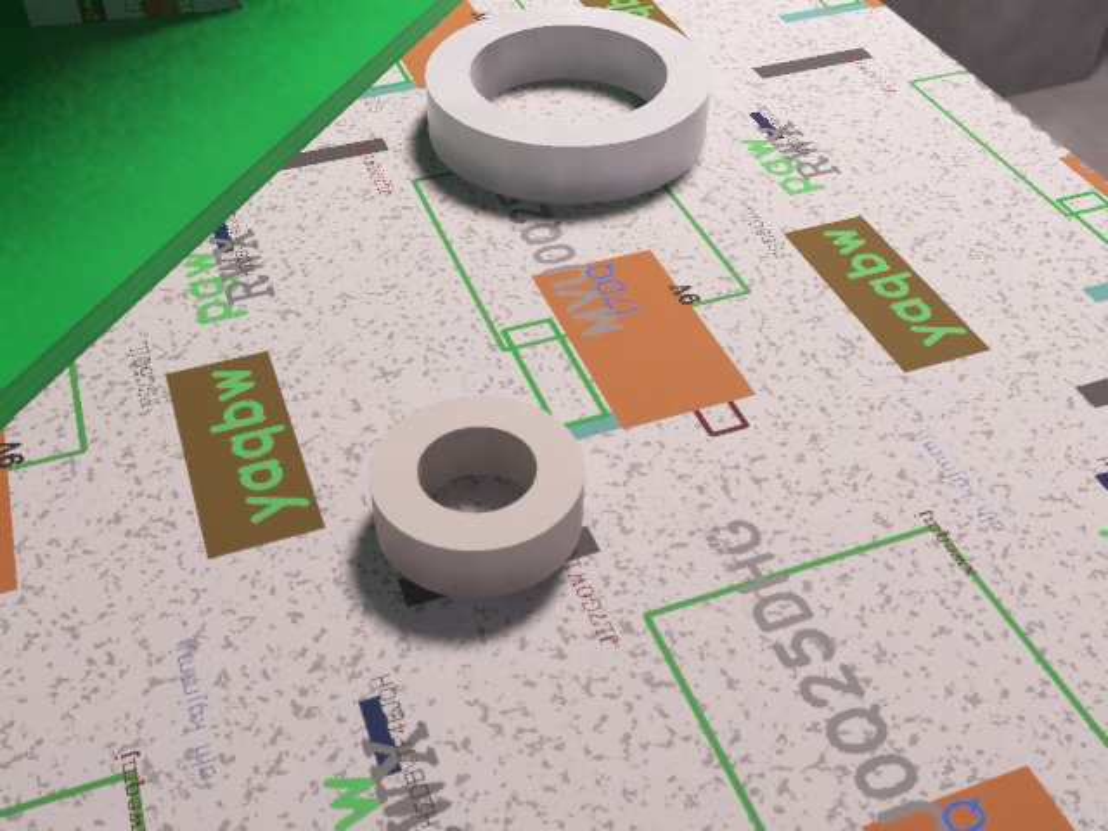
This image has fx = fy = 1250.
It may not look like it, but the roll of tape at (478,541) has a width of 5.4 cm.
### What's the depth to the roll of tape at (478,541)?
Depth: 30.8 cm.

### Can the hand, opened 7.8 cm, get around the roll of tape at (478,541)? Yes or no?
Yes

